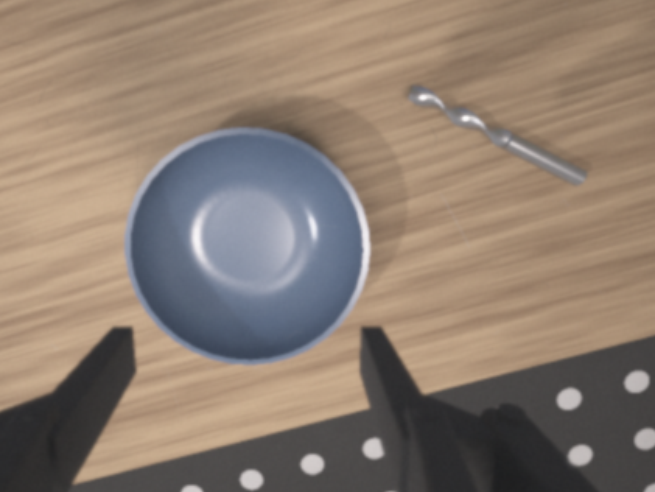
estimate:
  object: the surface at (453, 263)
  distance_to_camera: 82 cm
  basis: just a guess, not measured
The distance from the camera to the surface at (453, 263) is 29 cm.
